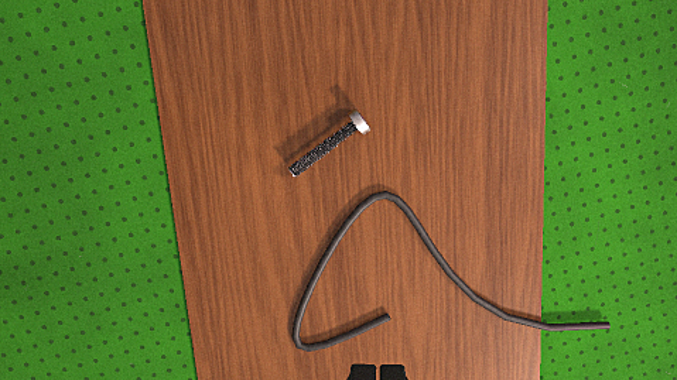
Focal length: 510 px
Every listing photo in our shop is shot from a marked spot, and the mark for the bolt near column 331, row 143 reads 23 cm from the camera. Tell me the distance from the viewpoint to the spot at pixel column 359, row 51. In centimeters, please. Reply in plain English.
Depth: 23 cm.
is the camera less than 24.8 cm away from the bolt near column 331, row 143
Yep
